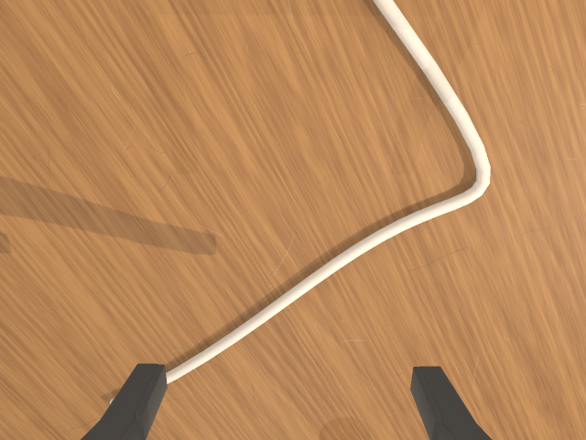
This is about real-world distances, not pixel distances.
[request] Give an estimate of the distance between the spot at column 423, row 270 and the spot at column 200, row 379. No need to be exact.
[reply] about 15 cm
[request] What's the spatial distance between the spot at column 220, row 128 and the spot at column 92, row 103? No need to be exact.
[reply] about 6 cm
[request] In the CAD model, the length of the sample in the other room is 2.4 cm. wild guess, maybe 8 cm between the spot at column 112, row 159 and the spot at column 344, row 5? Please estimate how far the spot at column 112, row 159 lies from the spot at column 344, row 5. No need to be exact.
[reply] about 13 cm
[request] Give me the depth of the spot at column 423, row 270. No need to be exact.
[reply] about 21 cm
